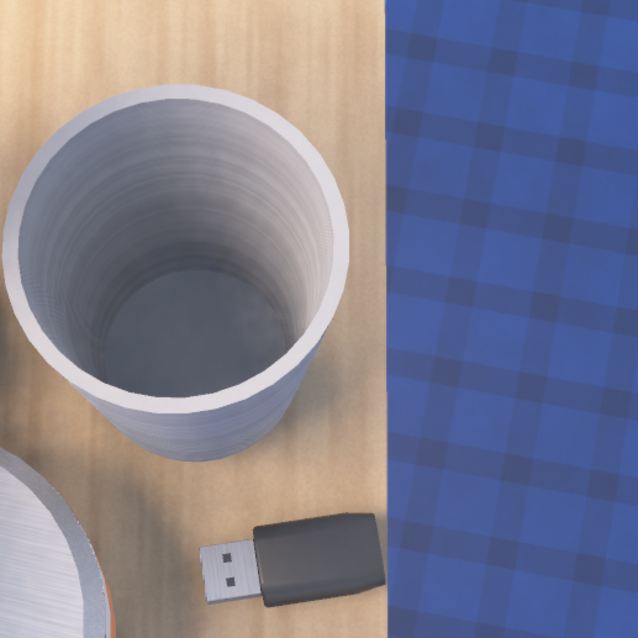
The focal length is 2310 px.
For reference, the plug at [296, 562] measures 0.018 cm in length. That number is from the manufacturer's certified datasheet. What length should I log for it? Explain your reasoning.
0.018 cm can't be right, so I'll go by the picture.
Depth ≈ 49.2 cm
Edge pixels: (202, 576), (379, 548)
Span in pixels = sqrt((379 - 202)^2 + (576 - 548)^2) = 179 px
Physical span = depth * span in pixels / focal length = 49.2 * 179 / 2310 = 3.8 cm
